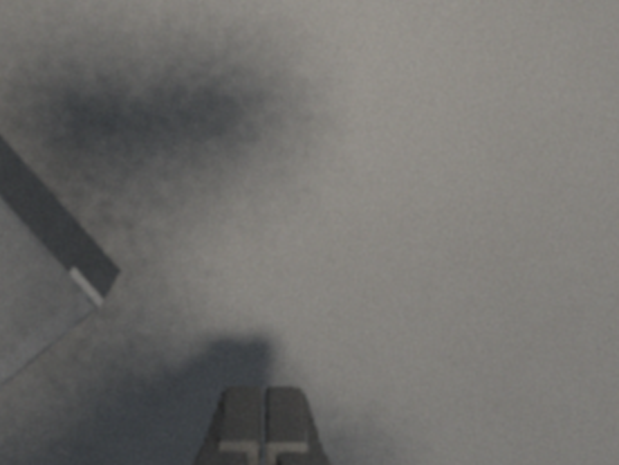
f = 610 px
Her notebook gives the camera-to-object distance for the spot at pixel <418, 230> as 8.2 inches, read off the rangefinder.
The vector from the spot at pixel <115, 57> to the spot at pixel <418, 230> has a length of 4.5 inches.
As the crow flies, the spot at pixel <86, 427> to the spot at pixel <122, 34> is 5.2 inches.
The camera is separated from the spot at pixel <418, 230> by 8.2 inches.
